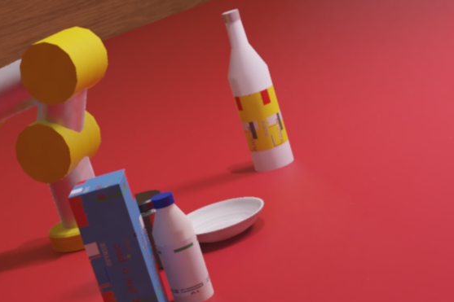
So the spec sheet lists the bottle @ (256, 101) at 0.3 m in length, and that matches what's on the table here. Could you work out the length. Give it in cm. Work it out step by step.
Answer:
Physical size ≈ 30.0 cm (given)
There's nothing to calculate: the length is 30.0 cm.
